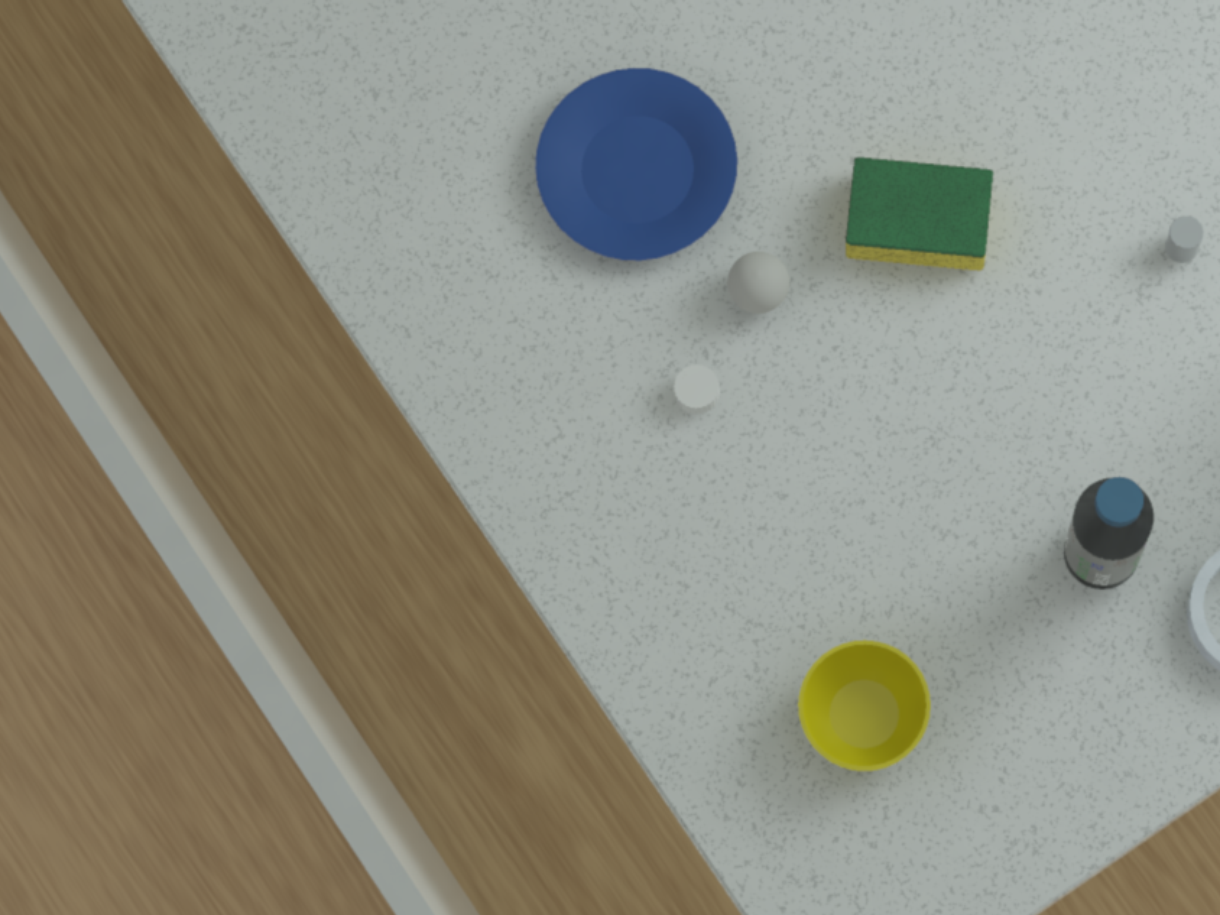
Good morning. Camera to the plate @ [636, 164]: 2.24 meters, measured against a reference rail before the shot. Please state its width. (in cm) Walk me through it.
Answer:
Depth ≈ 224.0 cm, as given
Opposite edges: (535, 164), (736, 164)
Apparent size = 736 − 535 = 201 px
Focal length ≈ 3440 px
Actual size = depth × apparent size / focal length = 224.0 × 201 / 3440 = 13.1 cm
